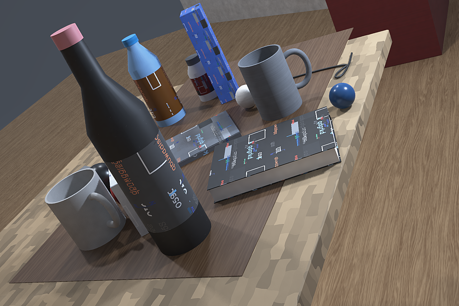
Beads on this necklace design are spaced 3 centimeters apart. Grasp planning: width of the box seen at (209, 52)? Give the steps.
Distance from the camera ≈ 99.3 cm
Opposite edges: (199, 58), (221, 49)
Apparent span = √((221 − 199)² + (58 − 49)²) = 24 px
Focal length ≈ 530 px
True span = distance from the camera × apparent span / focal length = 99.3 × 24 / 530 = 4.5 cm
